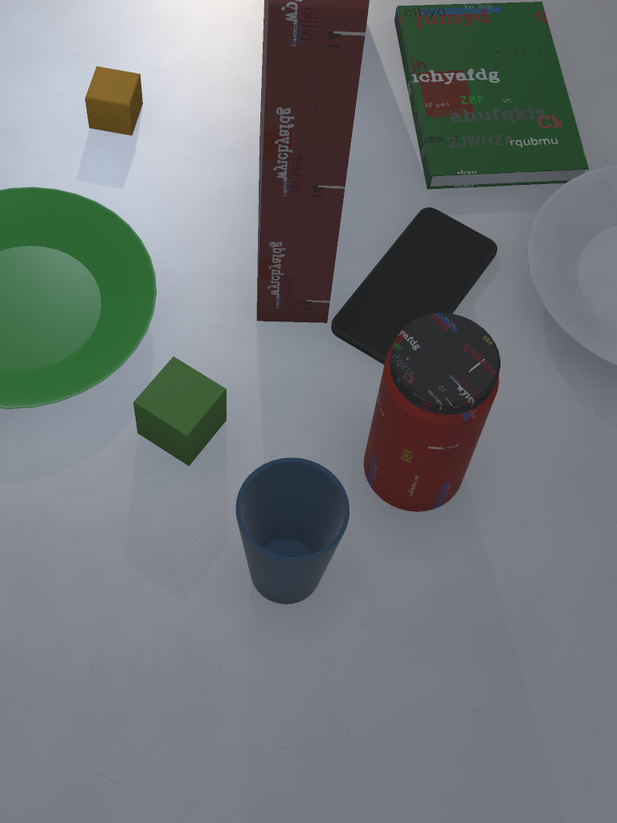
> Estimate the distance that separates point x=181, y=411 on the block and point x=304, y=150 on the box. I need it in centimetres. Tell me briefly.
They're about 19.4 cm apart.
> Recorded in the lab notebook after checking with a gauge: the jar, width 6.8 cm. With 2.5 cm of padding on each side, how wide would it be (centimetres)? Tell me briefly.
It works out to 11.8 cm.
